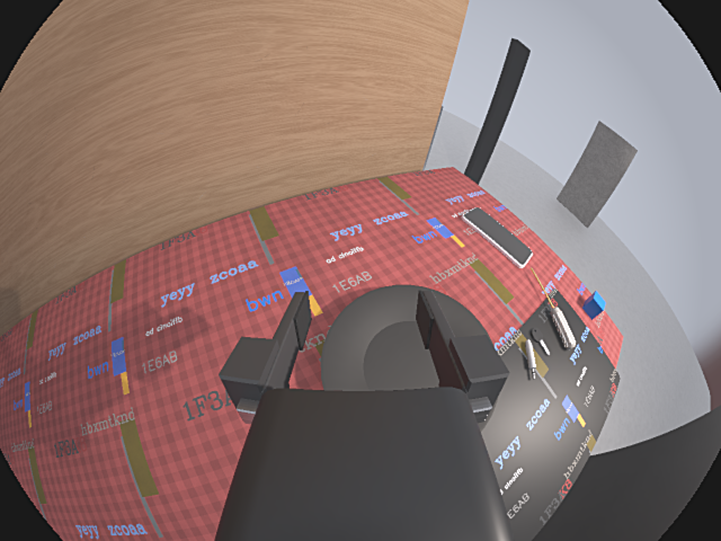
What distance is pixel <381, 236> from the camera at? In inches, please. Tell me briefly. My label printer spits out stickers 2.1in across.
The z-distance from the camera to pixel <381, 236> is 14in.
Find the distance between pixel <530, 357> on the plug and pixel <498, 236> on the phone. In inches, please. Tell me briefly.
As the crow flies, pixel <530, 357> on the plug to pixel <498, 236> on the phone is 9in.
